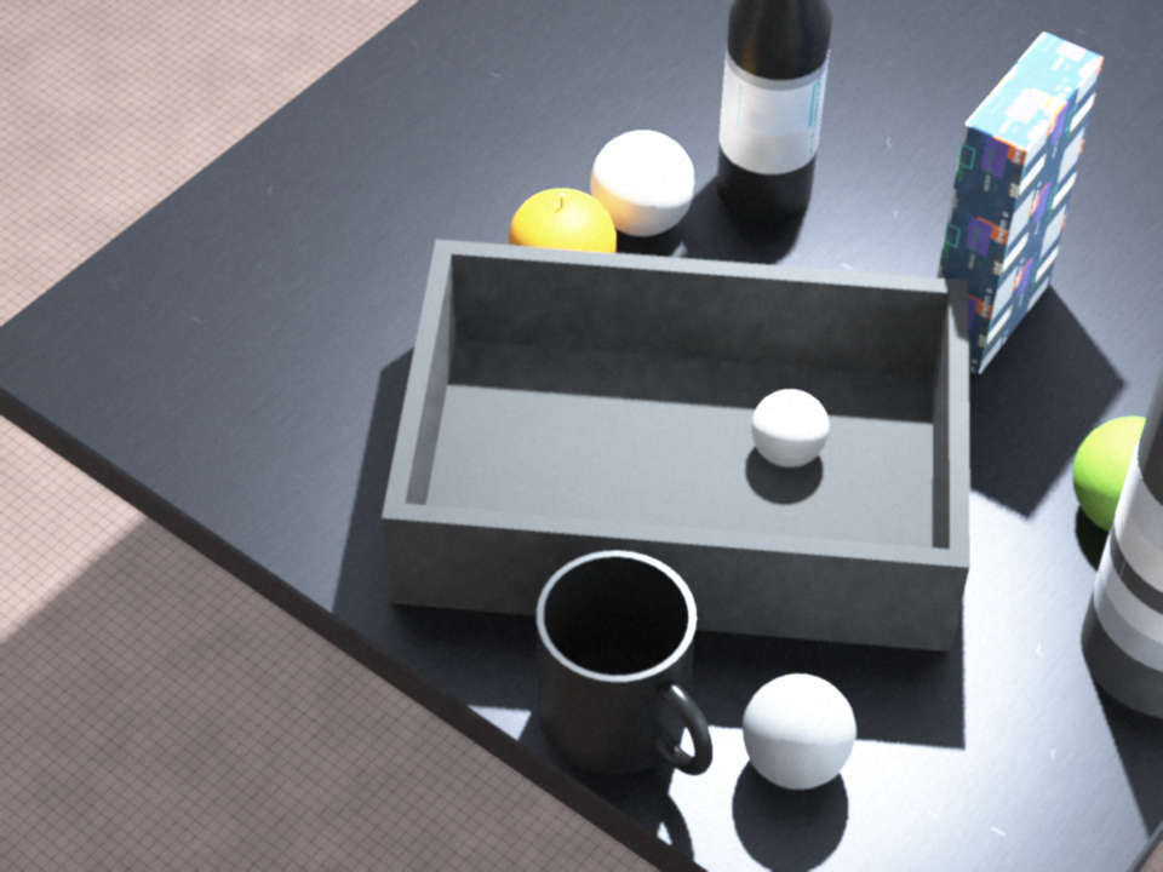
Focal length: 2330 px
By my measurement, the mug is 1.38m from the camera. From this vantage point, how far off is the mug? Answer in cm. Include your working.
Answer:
Depth ≈ 138.0 cm (your figure)
Answer: 138.0 cm
